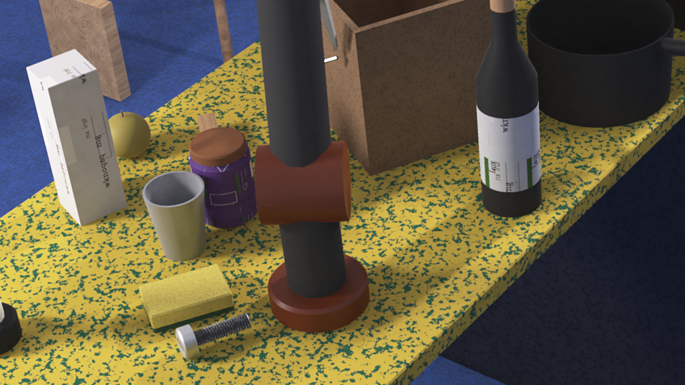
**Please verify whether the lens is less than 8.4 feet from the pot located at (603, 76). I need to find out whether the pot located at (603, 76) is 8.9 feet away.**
Yes.

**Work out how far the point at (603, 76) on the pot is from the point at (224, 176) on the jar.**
1.7 feet.

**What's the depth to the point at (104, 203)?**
6.9 feet.

